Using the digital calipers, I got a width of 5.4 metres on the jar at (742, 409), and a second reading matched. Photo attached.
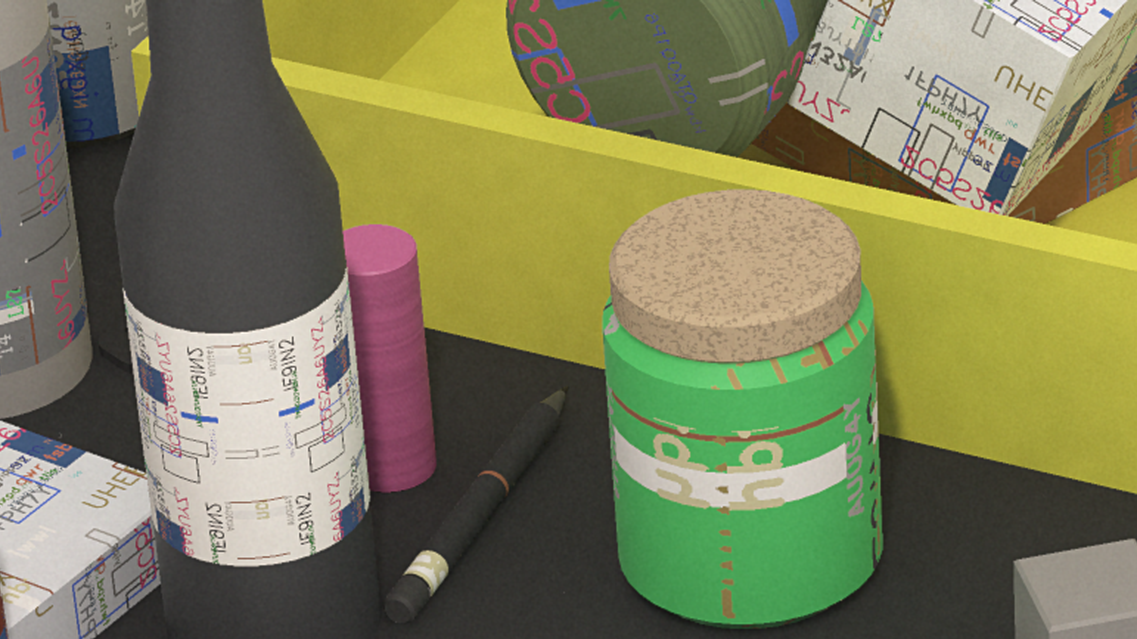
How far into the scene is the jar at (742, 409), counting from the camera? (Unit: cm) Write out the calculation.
5.4 metres can't be right, so I'll go by the picture.
True size ≈ 7.3 cm
Edge pixels: (609, 418), (876, 400)
Apparent size = sqrt((876 - 609)^2 + (418 - 400)^2) = 268 px
Focal length ≈ 5910 px
Distance = focal length * true size / apparent size = 5910 * 7.3 / 268 = 161.0 cm
